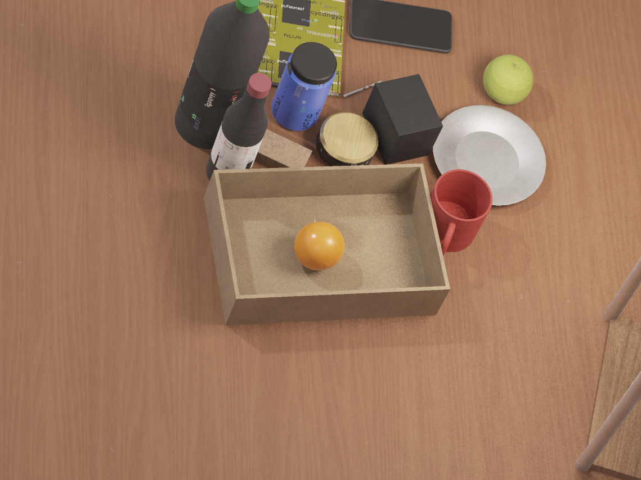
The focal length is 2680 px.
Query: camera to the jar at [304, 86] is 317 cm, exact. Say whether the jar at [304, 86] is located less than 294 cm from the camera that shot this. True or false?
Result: False.
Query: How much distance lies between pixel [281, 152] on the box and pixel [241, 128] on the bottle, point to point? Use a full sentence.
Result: From pixel [281, 152] on the box to pixel [241, 128] on the bottle it is 13 cm.
